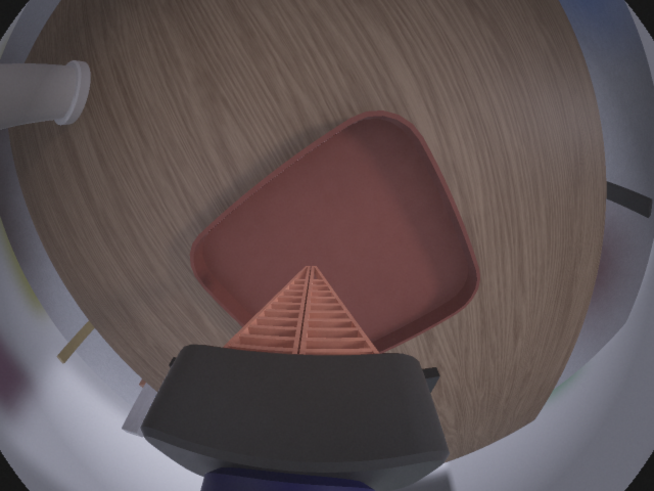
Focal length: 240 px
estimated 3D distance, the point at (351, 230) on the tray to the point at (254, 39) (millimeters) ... 201
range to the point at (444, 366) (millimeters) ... 312
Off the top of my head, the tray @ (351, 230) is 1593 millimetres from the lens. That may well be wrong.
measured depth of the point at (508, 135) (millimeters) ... 178
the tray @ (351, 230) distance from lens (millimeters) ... 220
